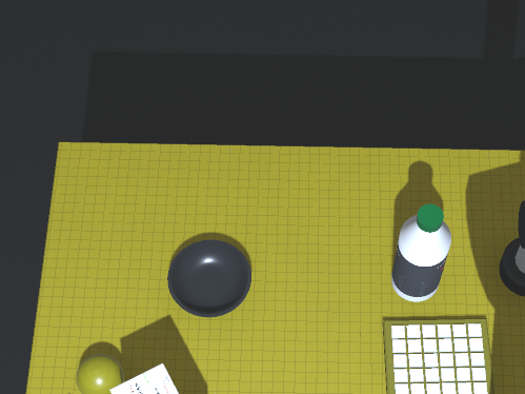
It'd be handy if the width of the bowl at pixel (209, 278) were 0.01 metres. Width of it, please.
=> 0.1 metres wide.
